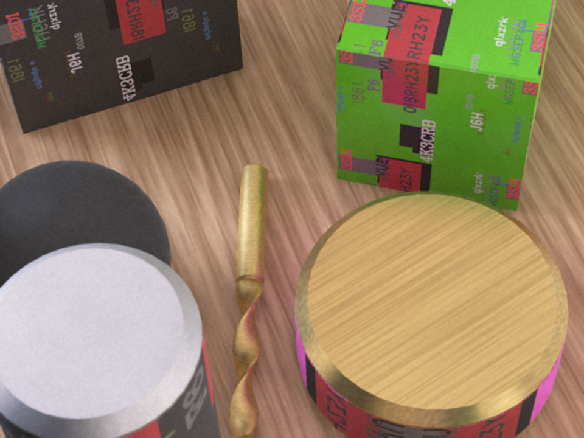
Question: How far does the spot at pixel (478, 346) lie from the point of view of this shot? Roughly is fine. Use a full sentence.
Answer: The range from the camera to the spot at pixel (478, 346) is 45 cm.

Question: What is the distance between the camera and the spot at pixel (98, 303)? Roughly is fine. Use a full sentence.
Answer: The camera is separated from the spot at pixel (98, 303) by 35 cm.

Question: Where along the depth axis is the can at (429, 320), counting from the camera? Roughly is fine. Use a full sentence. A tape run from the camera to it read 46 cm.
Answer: The camera is separated from the can at (429, 320) by 46 cm.

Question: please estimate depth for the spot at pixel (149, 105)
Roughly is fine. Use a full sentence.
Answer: Seen from the camera, the spot at pixel (149, 105) lies at a depth of 55 cm.

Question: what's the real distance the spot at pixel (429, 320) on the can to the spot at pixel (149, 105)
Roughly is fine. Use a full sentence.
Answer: The distance from the spot at pixel (429, 320) on the can to the spot at pixel (149, 105) is 15 cm.

